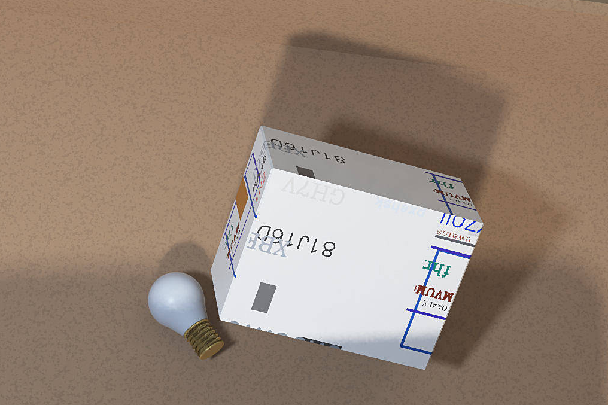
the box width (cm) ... 10.9
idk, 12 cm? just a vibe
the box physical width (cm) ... 10.9
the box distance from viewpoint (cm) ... 82.8
